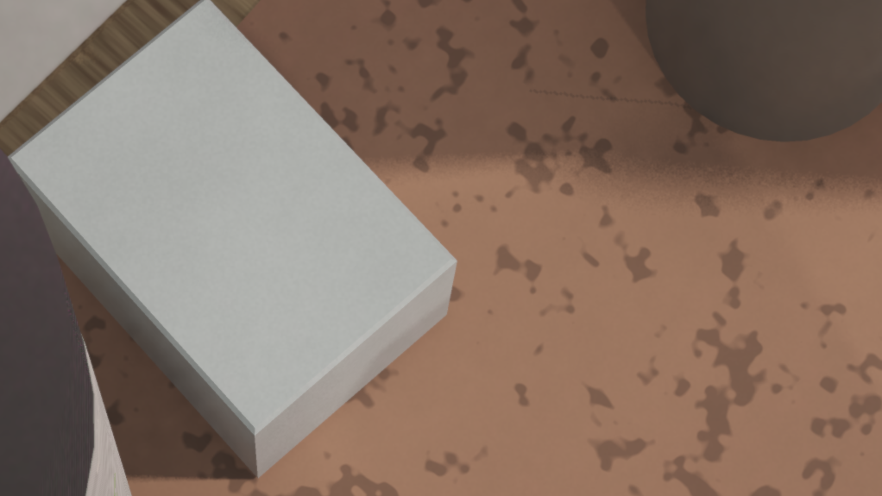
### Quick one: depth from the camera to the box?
442mm

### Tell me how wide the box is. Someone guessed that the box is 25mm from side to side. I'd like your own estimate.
72mm

